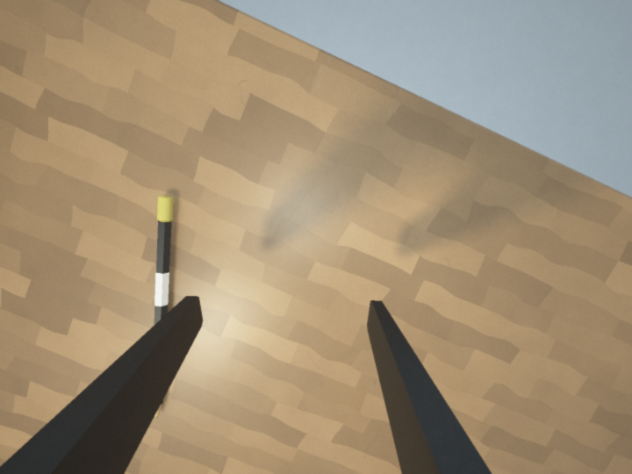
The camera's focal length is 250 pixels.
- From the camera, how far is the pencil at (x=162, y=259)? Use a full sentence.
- The camera is separated from the pencil at (x=162, y=259) by 14 cm.
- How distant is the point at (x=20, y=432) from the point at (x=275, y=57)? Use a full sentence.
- Between the point at (x=275, y=57) and the point at (x=20, y=432), the distance is 28.3 cm.
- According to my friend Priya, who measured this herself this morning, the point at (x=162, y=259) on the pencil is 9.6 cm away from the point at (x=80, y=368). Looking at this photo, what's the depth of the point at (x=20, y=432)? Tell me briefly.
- The depth of the point at (x=20, y=432) is 16.7 cm.
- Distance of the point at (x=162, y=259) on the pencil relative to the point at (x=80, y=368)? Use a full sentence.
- A string stretched from the point at (x=162, y=259) on the pencil to the point at (x=80, y=368) would measure 9.6 cm.
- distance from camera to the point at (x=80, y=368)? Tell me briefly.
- The point at (x=80, y=368) sits 15.9 cm from the camera.
